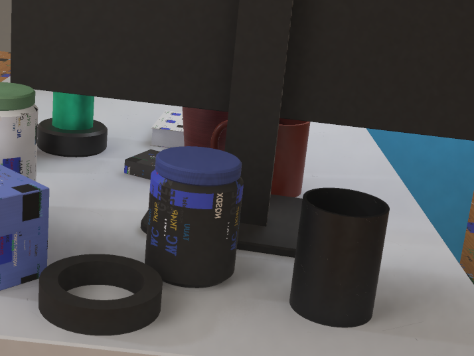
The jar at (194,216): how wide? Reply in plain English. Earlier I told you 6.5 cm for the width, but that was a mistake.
The width of the jar at (194,216) is 8.6 cm.
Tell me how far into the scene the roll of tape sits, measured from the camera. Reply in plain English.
Along the camera's viewing axis, the roll of tape is 61.8 cm out.
